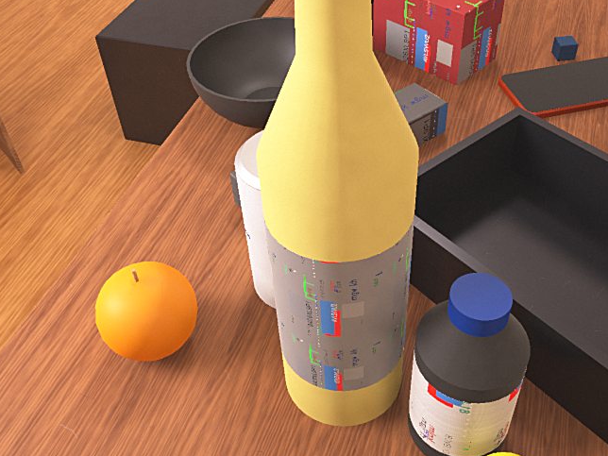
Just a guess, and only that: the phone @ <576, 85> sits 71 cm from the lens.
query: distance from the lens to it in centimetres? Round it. around 65 cm
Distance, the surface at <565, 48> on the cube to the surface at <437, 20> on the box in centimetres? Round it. around 14 cm
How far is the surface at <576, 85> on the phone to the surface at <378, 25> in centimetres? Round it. around 21 cm
